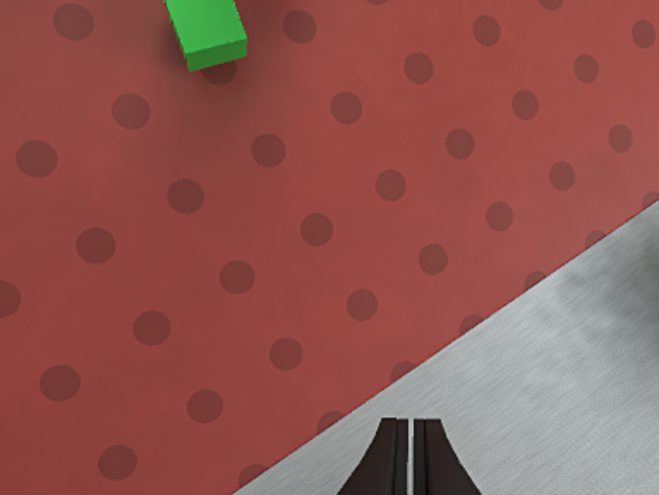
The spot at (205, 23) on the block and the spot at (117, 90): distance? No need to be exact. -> Approximately 7 centimeters
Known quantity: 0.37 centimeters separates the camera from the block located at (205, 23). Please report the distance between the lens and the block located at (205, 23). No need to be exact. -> That 0.37 centimeters doesn't fit this picture. I'd estimate 35 centimeters.
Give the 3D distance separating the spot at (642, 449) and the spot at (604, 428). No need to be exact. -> Approximately 11 centimeters
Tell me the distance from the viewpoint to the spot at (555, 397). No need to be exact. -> Approximately 121 centimeters
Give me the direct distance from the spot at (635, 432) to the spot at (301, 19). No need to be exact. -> Approximately 124 centimeters
